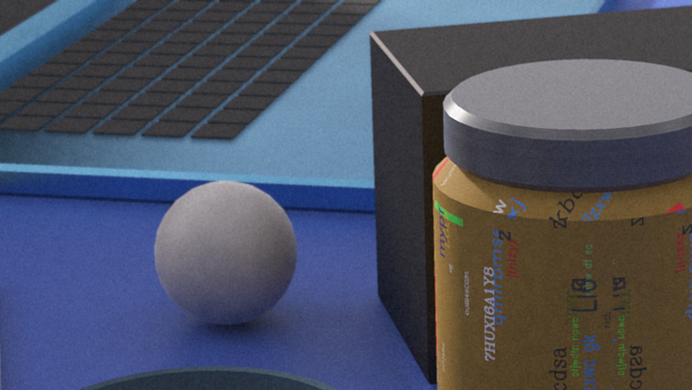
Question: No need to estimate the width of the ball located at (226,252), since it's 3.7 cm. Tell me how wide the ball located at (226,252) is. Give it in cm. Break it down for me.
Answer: True size = 3.7 cm, as given
There's nothing to calculate: the width is 3.7 cm.
